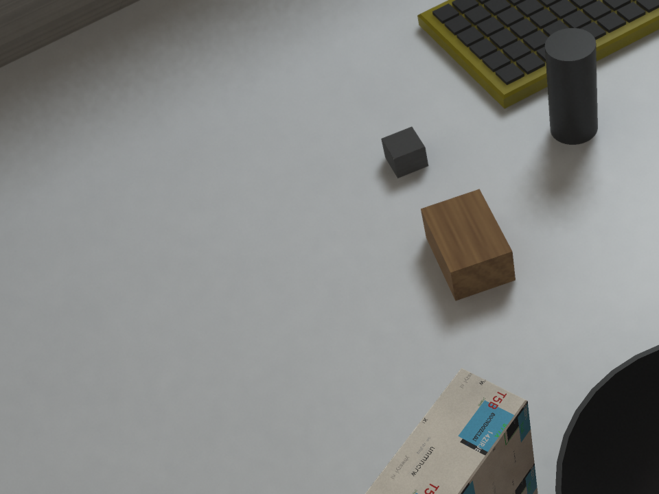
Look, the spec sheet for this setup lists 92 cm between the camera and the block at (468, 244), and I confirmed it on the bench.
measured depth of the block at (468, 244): 92 cm
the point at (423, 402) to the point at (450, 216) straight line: 15.6 cm
